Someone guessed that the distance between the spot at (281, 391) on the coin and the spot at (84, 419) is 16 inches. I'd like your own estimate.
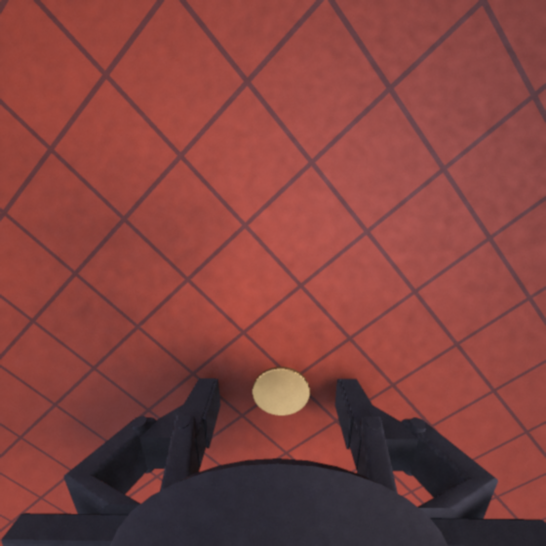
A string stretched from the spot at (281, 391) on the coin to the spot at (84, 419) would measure 3.8 inches.
